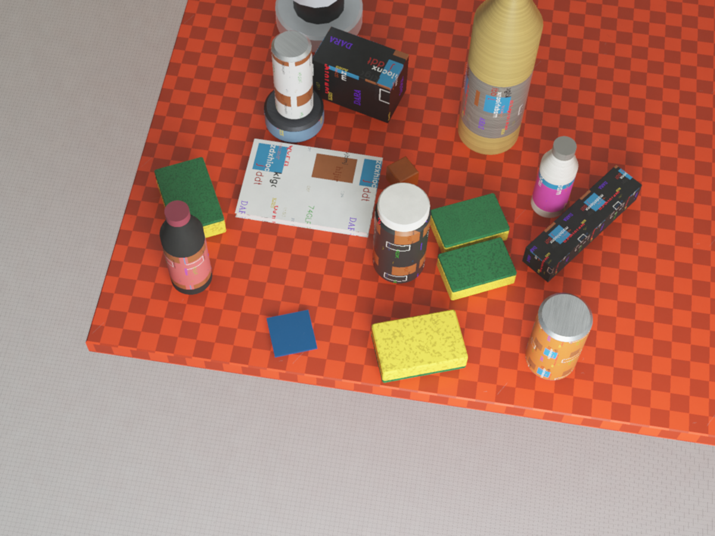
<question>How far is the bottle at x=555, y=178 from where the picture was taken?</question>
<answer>Approx. 1.55 meters.</answer>
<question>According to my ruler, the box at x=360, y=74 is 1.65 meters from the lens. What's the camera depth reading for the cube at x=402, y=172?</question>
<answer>Approx. 1.63 meters.</answer>
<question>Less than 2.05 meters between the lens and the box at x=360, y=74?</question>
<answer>Yes.</answer>
